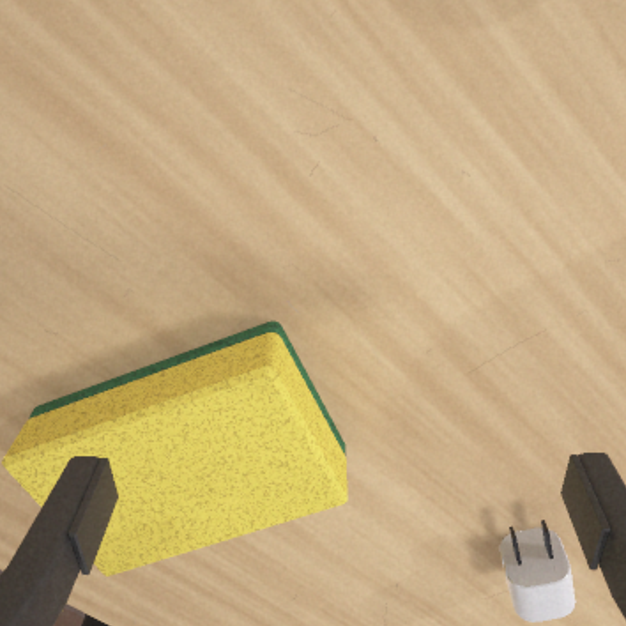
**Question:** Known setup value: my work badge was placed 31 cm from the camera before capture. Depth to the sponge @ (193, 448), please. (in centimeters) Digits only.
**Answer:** 21

